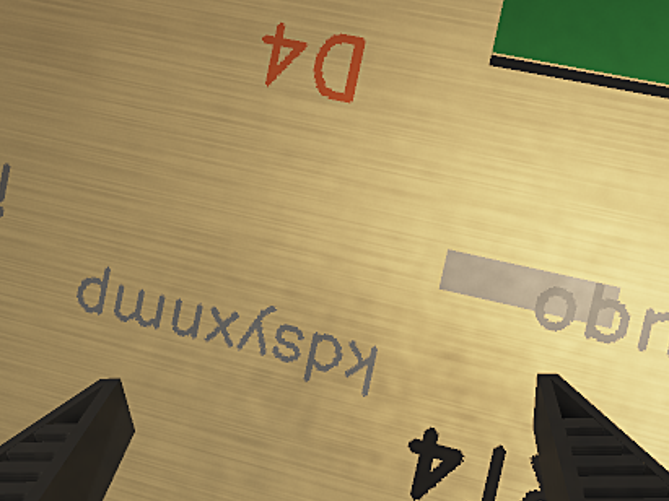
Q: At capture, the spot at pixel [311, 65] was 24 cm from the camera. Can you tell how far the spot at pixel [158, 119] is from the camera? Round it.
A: 25 cm.
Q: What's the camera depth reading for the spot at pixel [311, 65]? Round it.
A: 24 cm.
